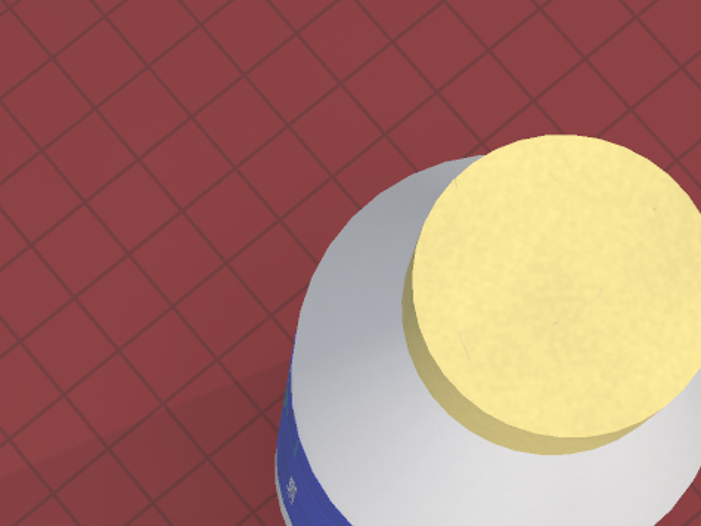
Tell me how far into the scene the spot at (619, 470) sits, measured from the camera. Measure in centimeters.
23.9cm
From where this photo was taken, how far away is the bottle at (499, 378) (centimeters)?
21.4cm
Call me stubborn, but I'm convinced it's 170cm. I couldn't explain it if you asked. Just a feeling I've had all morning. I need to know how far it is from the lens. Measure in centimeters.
21.4cm
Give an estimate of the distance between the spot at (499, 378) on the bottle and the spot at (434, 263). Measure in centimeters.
1.3cm
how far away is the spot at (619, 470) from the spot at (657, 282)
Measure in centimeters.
3cm
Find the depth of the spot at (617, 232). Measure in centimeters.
21.7cm
